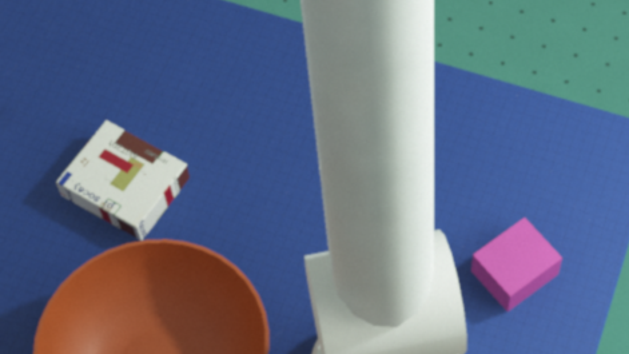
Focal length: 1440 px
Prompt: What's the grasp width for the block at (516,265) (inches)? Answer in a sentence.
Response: That'd be about 2.4 inches.

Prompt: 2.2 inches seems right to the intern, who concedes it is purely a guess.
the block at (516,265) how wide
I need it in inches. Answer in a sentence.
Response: That'd be about 2.4 inches.

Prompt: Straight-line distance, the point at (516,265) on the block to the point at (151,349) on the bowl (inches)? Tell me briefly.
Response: Estimated: 12.2 inches.

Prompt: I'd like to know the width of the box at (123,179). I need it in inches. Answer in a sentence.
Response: I'd put it at 3.5 inches.

